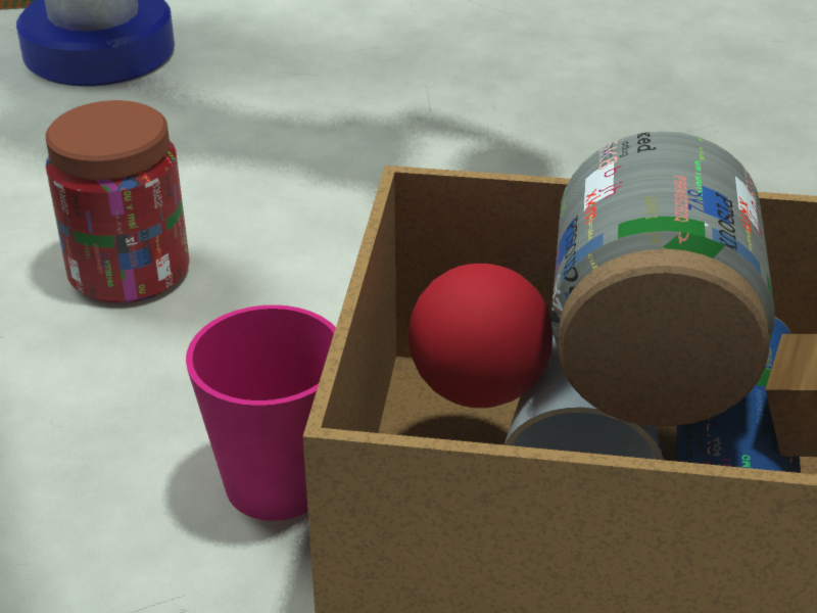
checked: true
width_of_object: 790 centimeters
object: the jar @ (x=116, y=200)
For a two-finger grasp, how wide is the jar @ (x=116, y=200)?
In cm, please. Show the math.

790 centimeters can't be right, so I'll go by the picture.
Distance ~ 73.2 cm
Opposite edges: (54, 209), (180, 193)
Size in the image = sqrt((180 - 54)**2 + (209 - 193)**2) = 127 px
Focal length ~ 1300 px
Physical size = distance * size in the image / focal length = 73.2 * 127 / 1300 = 7.2 cm
